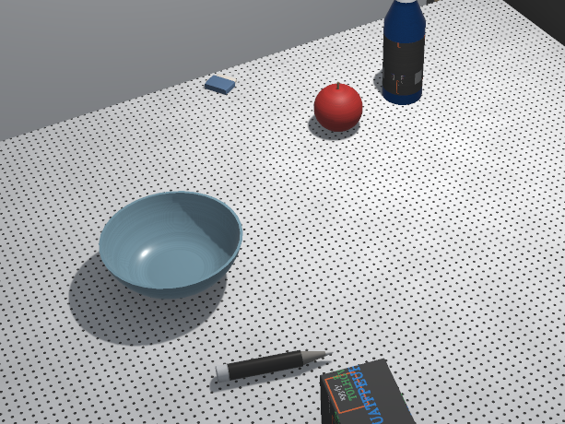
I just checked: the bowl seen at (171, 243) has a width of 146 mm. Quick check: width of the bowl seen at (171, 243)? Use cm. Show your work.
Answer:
True size = 14.6 cm, as given
There's nothing to calculate: the width is 14.6 cm.
